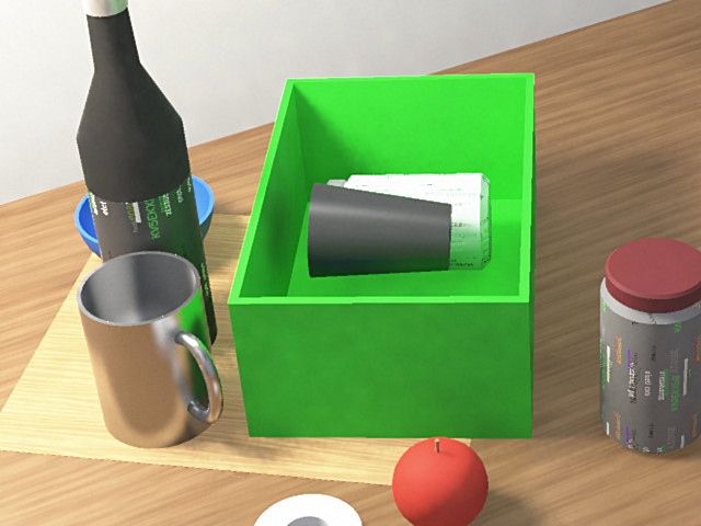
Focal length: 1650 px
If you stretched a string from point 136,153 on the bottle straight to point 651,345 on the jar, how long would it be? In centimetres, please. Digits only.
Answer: 37
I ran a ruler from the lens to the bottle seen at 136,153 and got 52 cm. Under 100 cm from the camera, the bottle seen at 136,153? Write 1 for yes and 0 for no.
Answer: 1
